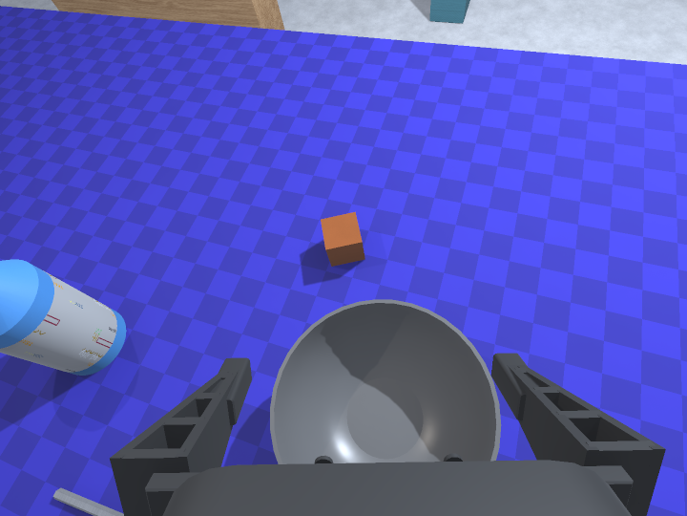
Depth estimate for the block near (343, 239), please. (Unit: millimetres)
Approx. 384 mm

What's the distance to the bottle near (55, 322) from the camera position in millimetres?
Approx. 325 mm

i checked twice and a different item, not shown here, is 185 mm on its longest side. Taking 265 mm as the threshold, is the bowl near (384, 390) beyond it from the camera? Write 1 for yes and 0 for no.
1

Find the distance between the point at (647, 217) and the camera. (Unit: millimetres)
Approx. 392 mm

